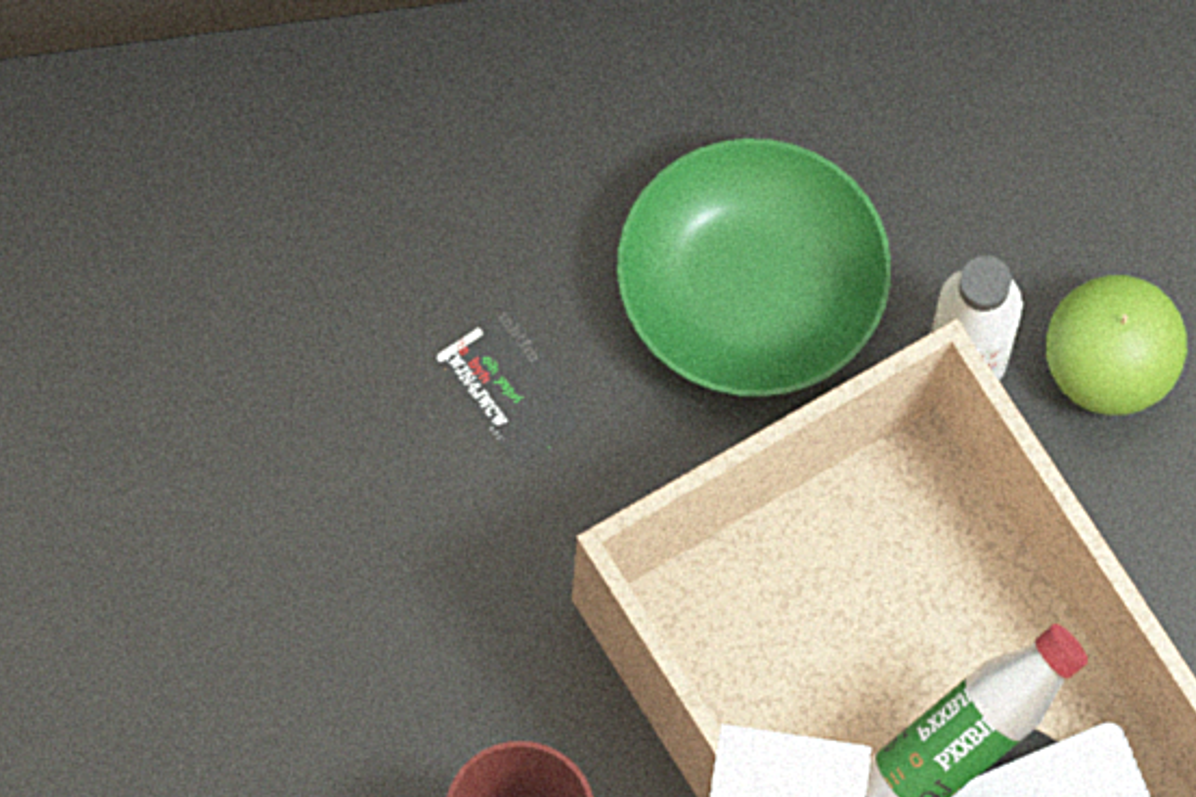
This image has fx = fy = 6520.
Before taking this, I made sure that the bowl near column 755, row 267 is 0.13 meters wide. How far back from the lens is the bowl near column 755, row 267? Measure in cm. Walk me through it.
True span ≈ 13.0 cm (given)
Opposite edges: (618, 267), (889, 267)
Span in pixels = 889 - 618 = 271 px
Depth = focal length * true span / span in pixels = 6520 * 13.0 / 271 = 312.8 cm
